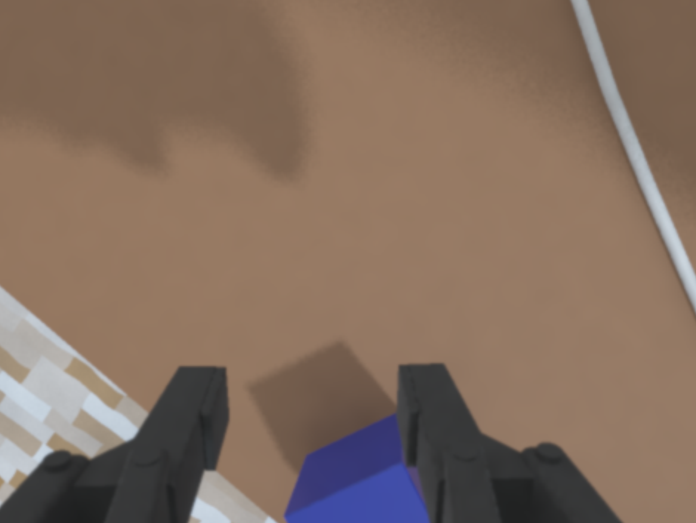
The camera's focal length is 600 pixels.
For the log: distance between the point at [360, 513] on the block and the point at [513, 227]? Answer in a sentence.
Taking depth into account, the point at [360, 513] on the block and the point at [513, 227] are 0.129 metres apart.
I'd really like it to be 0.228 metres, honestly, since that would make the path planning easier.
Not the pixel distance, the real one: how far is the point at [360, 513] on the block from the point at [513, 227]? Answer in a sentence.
A string stretched from the point at [360, 513] on the block to the point at [513, 227] would measure 0.129 metres.
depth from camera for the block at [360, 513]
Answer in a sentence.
The distance between the lens and the block at [360, 513] is 0.205 metres.
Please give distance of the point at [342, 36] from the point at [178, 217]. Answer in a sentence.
The 3D distance between the point at [342, 36] and the point at [178, 217] comes to 0.103 metres.
